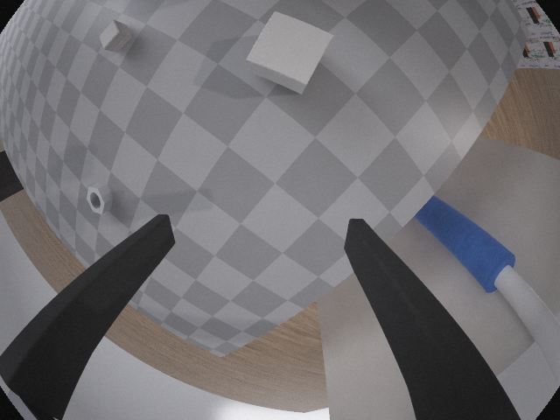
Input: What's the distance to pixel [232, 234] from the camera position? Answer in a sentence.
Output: Pixel [232, 234] sits about 19.8 cm away.
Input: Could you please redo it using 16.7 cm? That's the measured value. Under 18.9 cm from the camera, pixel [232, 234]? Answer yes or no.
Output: yes
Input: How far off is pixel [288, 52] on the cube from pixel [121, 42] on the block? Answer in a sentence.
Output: I get 14.7 cm.
